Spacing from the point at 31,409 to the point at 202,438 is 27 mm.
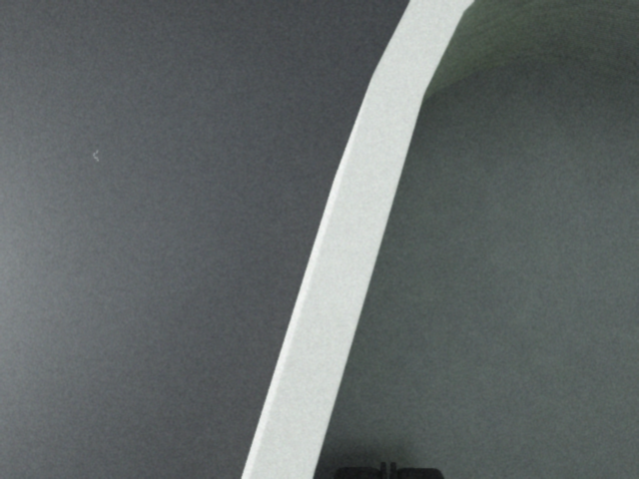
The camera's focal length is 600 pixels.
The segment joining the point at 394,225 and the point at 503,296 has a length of 22 mm.
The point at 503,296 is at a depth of 99 mm.
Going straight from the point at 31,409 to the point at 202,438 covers 27 mm.
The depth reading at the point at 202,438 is 95 mm.
